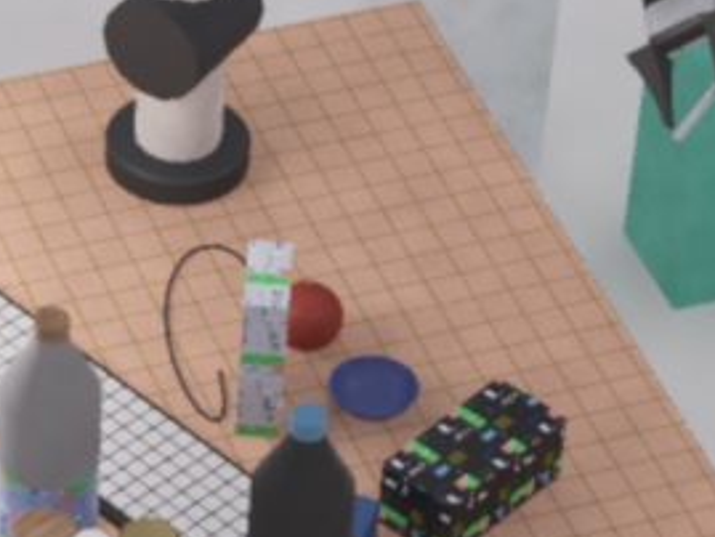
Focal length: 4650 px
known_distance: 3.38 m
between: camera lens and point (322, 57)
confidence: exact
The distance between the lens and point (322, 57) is 3.38 m.
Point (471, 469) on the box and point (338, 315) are 0.19 m apart.
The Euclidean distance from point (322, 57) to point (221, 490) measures 0.48 m.
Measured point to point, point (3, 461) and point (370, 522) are 0.25 m apart.
